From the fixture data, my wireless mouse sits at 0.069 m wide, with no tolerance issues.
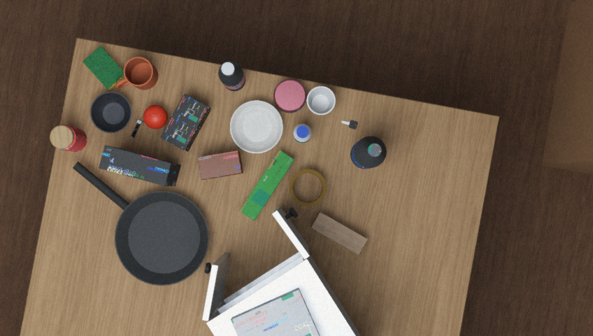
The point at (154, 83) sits 2.4 m from the camera.
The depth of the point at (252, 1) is 3.3 m.
